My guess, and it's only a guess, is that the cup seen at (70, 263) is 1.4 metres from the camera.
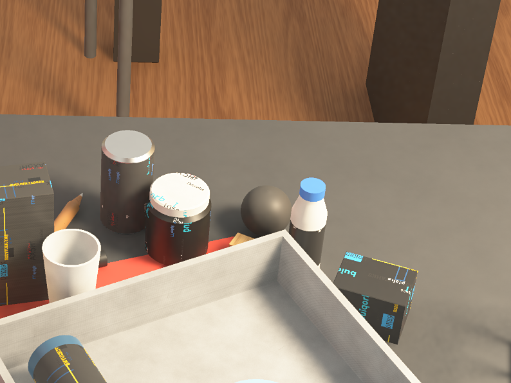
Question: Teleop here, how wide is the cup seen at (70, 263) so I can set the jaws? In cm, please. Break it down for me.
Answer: Depth ≈ 159.3 cm
Edges: (44, 267), (98, 260)
Size in the image = √((98 − 44)² + (267 − 260)²) = 54 px
Focal length ≈ 1420 px
Physical size = depth × size in the image ÷ focal length = 159.3 × 54 ÷ 1420 = 6.1 cm
